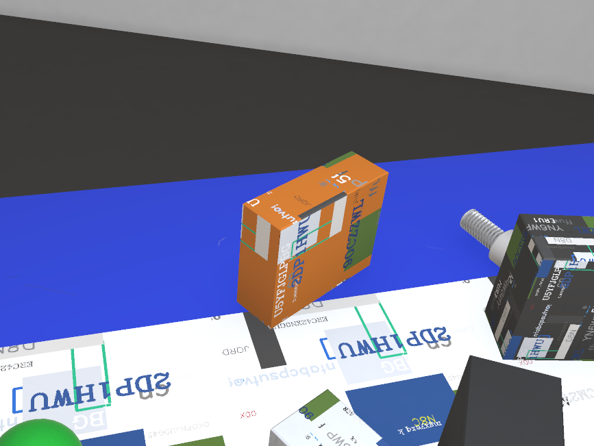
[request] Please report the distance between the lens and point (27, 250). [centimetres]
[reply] 44.1 cm
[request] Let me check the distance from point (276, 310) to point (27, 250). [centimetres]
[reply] 16.3 cm
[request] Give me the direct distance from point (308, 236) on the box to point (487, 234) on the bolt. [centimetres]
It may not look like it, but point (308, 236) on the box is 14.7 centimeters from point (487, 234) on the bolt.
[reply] 14.7 cm
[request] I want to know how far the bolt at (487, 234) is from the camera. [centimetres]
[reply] 47 cm
